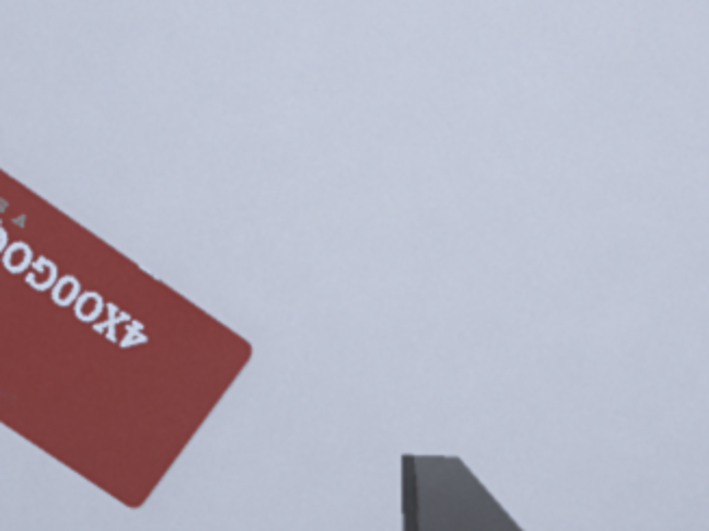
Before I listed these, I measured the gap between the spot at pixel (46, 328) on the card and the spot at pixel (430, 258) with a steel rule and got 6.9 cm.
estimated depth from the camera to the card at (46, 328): 11.8 cm
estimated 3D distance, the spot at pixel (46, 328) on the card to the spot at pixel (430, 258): 6.9 cm
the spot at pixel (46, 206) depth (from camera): 11.3 cm
